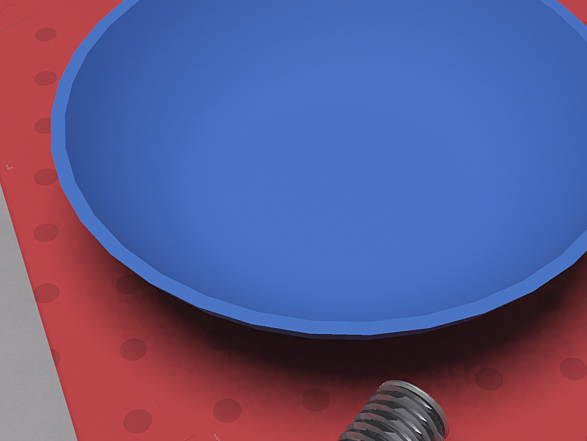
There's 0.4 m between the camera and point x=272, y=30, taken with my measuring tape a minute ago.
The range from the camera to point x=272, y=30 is 0.4 m.
